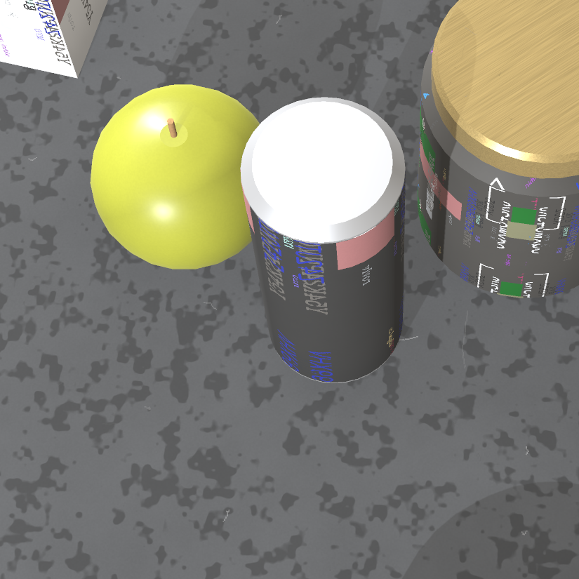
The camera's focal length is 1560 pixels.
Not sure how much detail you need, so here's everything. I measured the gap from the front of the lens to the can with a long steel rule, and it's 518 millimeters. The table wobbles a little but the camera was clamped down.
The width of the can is 54 millimeters.
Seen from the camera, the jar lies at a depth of 557 millimeters.
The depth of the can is 518 millimeters.
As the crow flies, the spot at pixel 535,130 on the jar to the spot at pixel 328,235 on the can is 91 millimeters.
